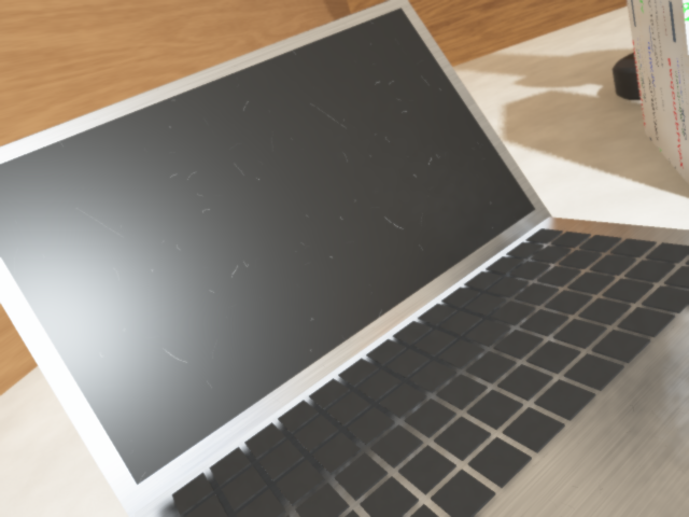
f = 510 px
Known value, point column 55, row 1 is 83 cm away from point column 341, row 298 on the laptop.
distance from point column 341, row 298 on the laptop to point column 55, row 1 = 83 cm
